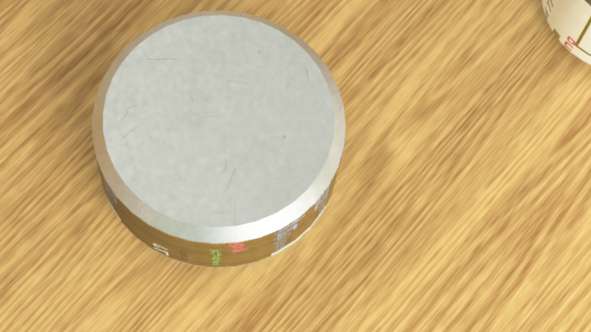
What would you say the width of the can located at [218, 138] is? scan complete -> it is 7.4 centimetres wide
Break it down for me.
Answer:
Real size = 7.4 cm (as stated)
So the width is 7.4 cm.
